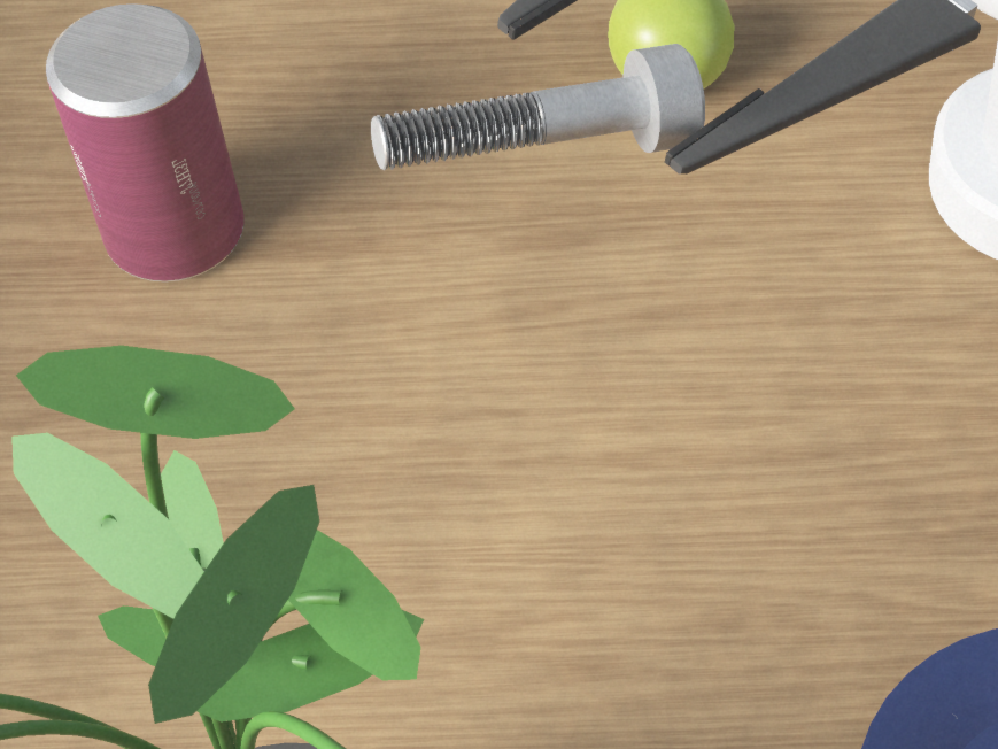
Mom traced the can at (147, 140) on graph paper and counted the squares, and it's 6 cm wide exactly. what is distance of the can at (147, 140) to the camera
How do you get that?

Physical size ≈ 6.0 cm (from the question)
Edge pixels: (77, 166), (218, 119)
Size in the image = √((218 - 77)² + (166 - 119)²) = 149 px
Focal length ≈ 2200 px
Depth = focal length × physical size / size in the image = 2200 × 6.0 / 149 = 88.6 cm
